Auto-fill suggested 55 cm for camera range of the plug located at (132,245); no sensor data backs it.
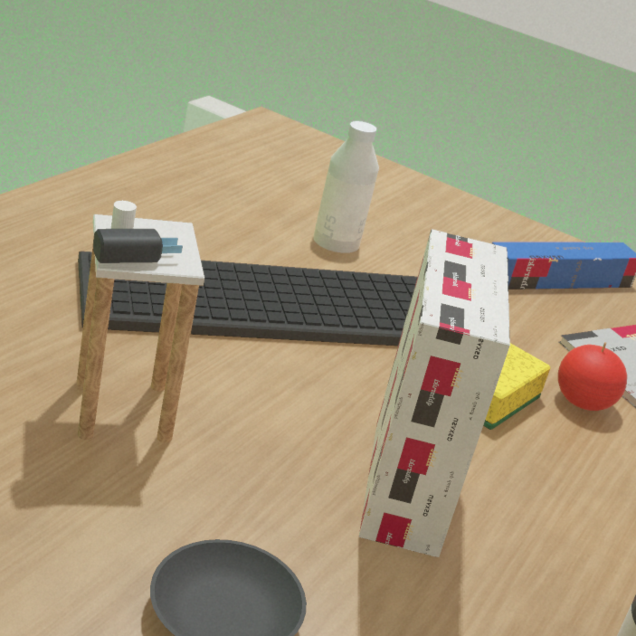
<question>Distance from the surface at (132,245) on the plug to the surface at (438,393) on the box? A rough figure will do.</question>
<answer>25 cm</answer>
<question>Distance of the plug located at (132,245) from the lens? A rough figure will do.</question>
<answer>82 cm</answer>
